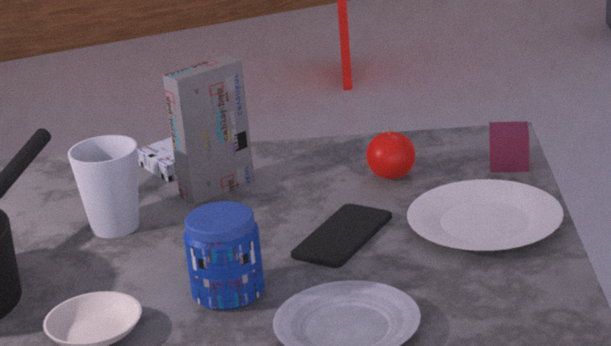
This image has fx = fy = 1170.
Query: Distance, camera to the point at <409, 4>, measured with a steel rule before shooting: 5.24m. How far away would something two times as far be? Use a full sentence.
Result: That comes to 10.48m.
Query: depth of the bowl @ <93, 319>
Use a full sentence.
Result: Measured from the camera, the bowl @ <93, 319> is 1.35m away.
